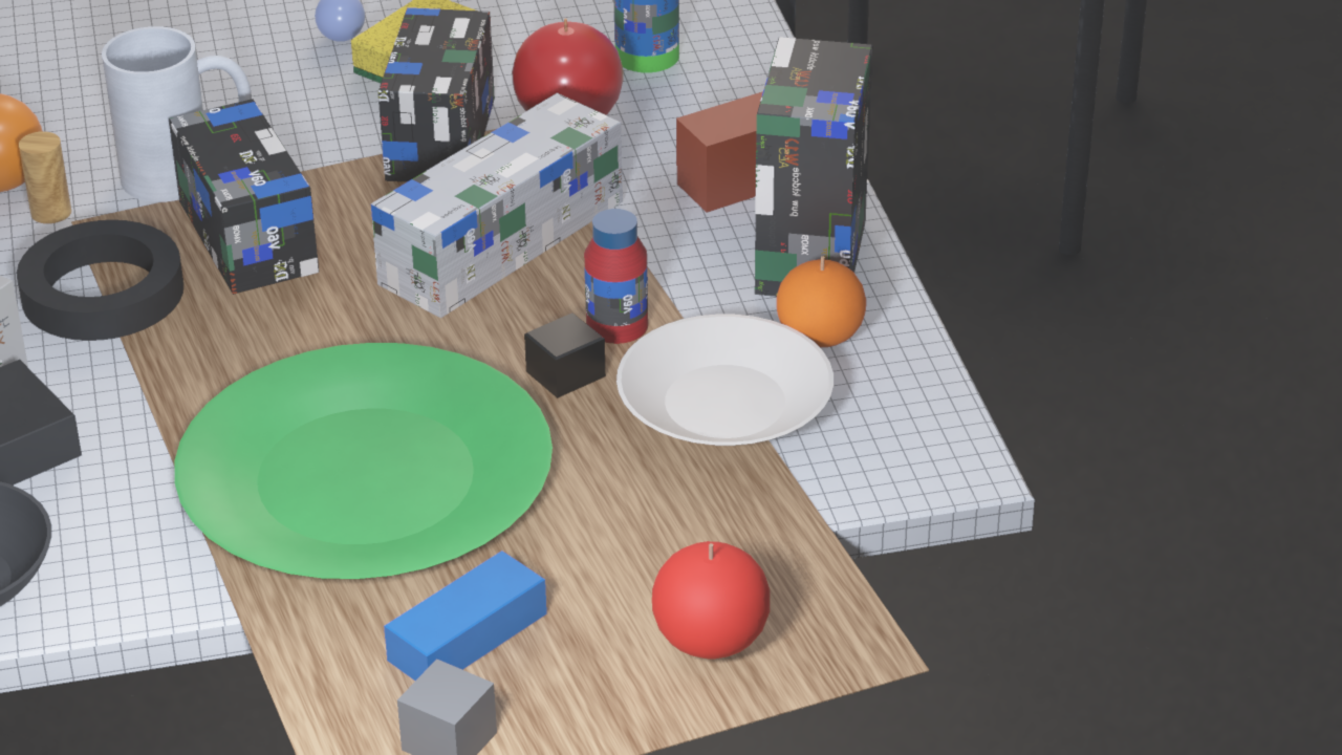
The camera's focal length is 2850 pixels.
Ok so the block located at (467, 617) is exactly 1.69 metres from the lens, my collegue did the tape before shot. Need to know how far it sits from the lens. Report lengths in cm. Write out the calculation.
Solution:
Depth ≈ 169.0 cm, as given
So the depth is 169.0 cm.
